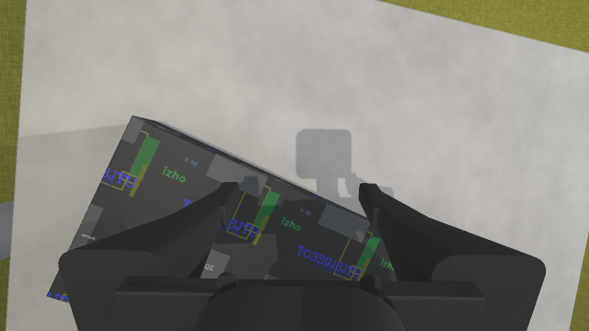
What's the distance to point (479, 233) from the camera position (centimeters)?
30.6 centimetres
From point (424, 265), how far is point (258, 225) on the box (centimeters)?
14.9 centimetres
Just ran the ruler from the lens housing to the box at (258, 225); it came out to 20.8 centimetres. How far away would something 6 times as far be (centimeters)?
124.8 centimetres
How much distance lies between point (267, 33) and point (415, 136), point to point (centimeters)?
17.7 centimetres
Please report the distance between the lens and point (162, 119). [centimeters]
23.6 centimetres
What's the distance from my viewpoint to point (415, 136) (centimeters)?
28.2 centimetres
